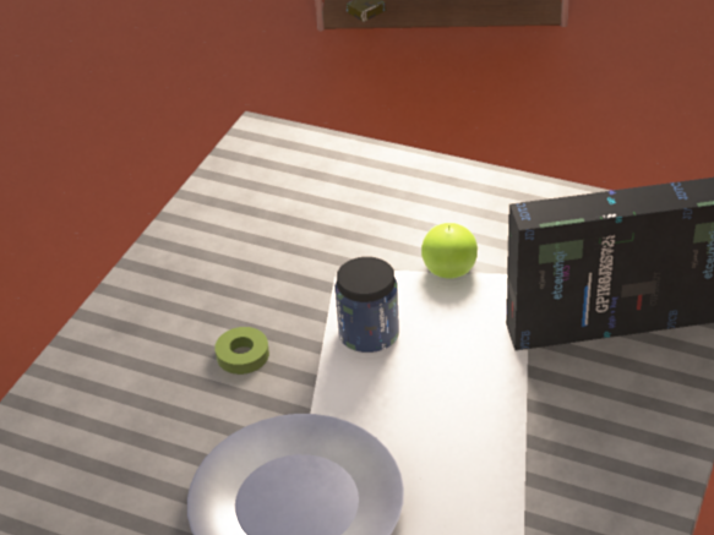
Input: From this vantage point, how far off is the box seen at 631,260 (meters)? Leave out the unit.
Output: 1.68
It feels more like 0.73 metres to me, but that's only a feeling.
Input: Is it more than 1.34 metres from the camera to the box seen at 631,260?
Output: yes
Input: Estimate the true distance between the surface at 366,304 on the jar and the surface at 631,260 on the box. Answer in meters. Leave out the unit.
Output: 0.34
